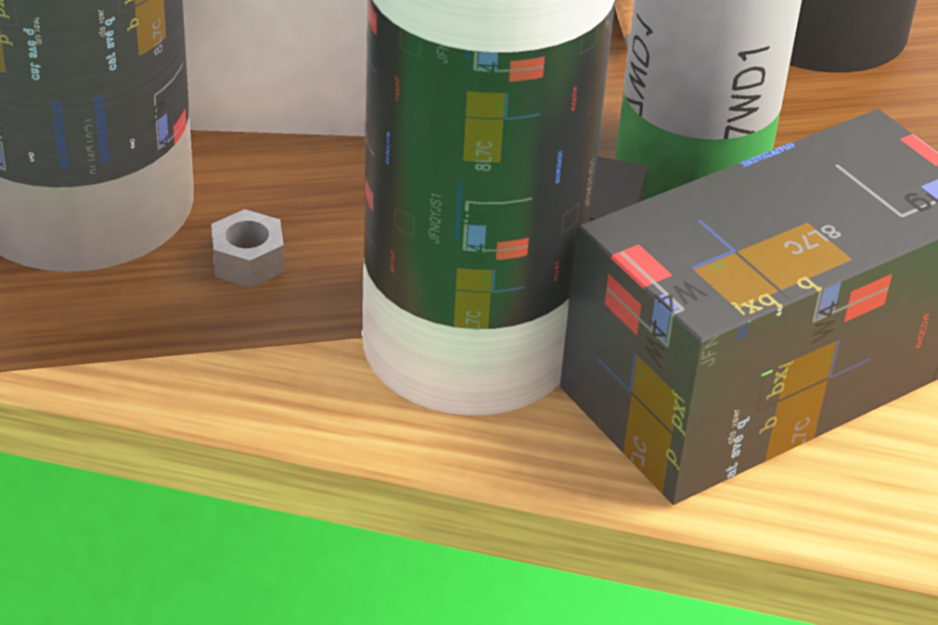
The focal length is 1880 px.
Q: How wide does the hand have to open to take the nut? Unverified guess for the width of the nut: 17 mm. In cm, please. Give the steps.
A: Depth ≈ 69.0 cm
Edges: (212, 250), (282, 246)
Size in the image = sqrt((282 - 212)^2 + (250 - 246)^2) = 70 px
Real size = depth * size in the image / focal length = 69.0 * 70 / 1880 = 2.6 cm
